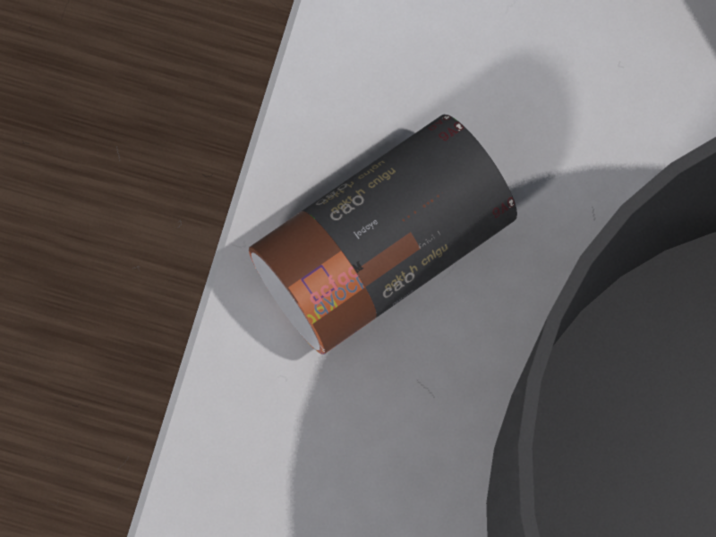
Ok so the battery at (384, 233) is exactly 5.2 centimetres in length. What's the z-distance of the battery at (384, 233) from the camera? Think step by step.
True size = 5.2 cm (your figure)
Endpoints: (278, 305), (492, 159)
Size in pixels = √((492 − 278)² + (305 − 159)²) = 259 px
Focal length ≈ 2200 px
Distance from the camera = focal length × true size / size in pixels = 2200 × 5.2 / 259 = 44.2 cm
